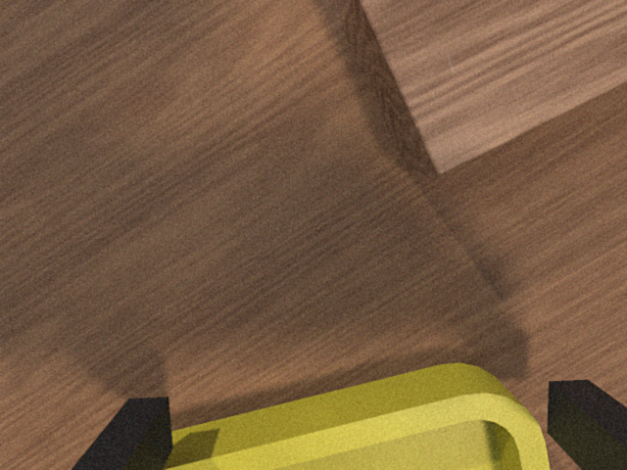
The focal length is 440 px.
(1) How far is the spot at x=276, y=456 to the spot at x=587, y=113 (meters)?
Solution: ~0.12 metres
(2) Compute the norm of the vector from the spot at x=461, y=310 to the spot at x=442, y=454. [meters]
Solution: ~0.04 metres
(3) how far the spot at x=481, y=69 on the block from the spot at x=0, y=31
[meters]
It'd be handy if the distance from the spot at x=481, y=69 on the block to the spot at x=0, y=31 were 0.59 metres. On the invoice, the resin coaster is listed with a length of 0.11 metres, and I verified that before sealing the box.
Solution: ~0.11 metres
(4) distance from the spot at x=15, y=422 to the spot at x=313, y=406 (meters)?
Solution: ~0.08 metres
